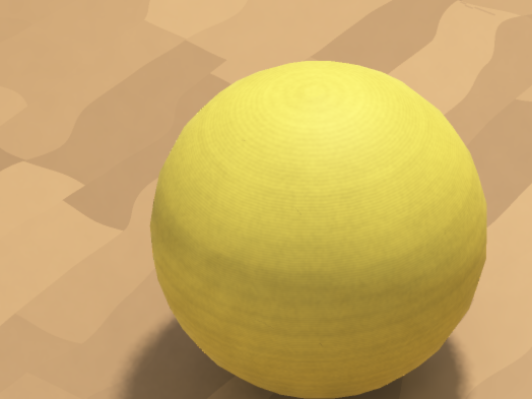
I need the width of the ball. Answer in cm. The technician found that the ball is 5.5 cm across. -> 5.5
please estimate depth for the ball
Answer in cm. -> 42.4
